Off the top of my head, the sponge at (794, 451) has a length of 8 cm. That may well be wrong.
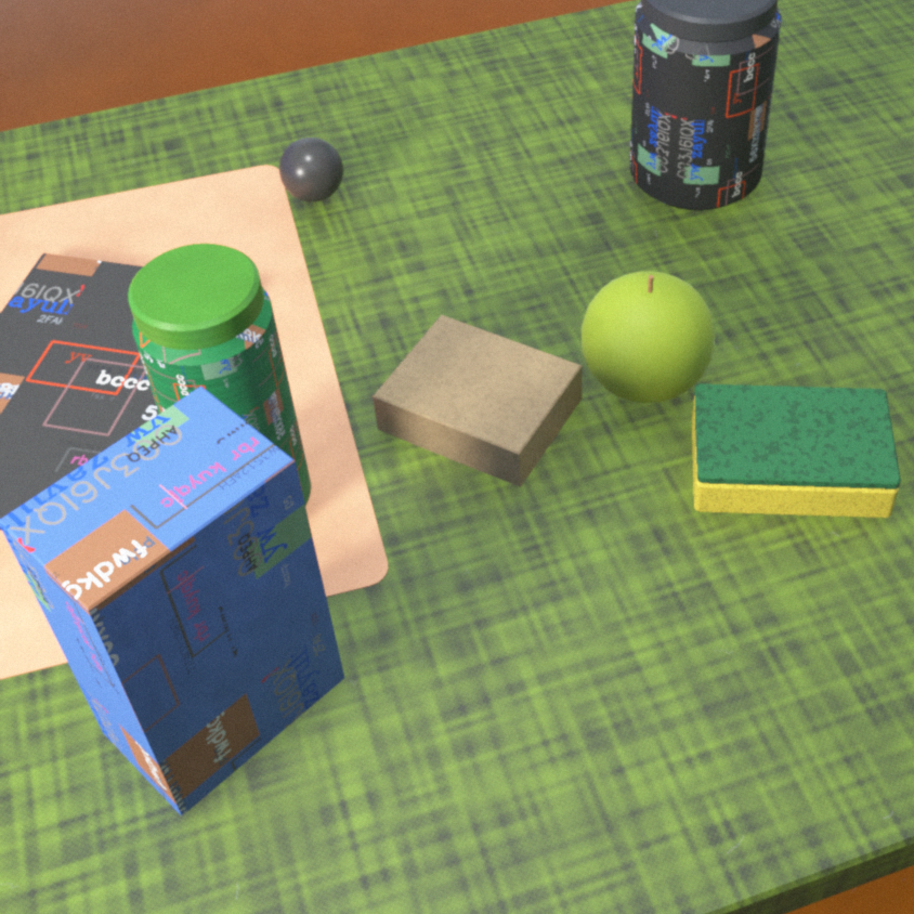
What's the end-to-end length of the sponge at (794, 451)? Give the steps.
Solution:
Depth ≈ 66.8 cm
Opposite edges: (692, 447), (896, 453)
Size in the image = sqrt((896 - 692)^2 + (453 - 447)^2) = 204 px
Focal length ≈ 1360 px
True size = depth * size in the image / focal length = 66.8 * 204 / 1360 = 10.0 cm
